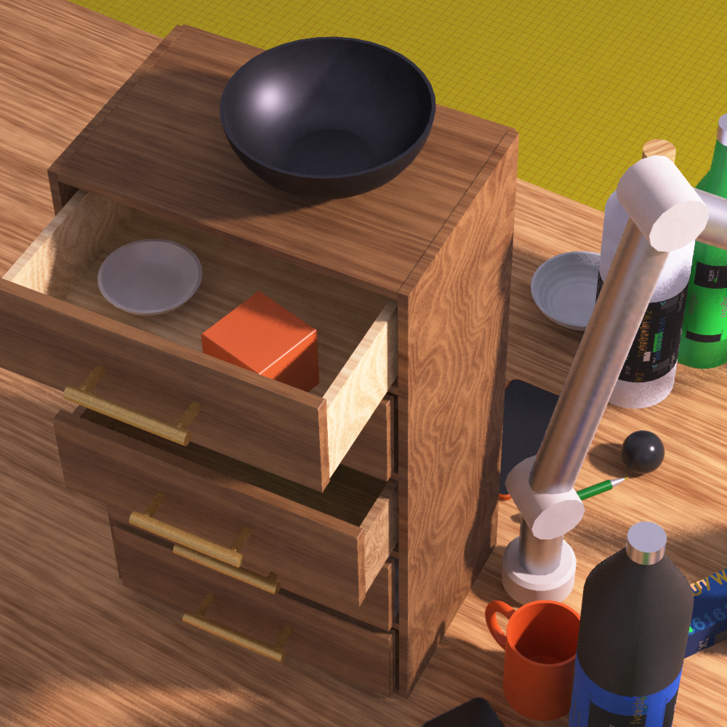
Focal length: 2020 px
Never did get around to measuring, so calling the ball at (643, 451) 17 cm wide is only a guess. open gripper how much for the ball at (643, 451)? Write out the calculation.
Distance ≈ 196.9 cm
Opposite edges: (627, 436), (657, 467)
Size in the image = √((657 - 627)² + (467 - 436)²) = 43 px
Actual size = distance · size in the image / focal length = 196.9 · 43 / 2020 = 4.2 cm
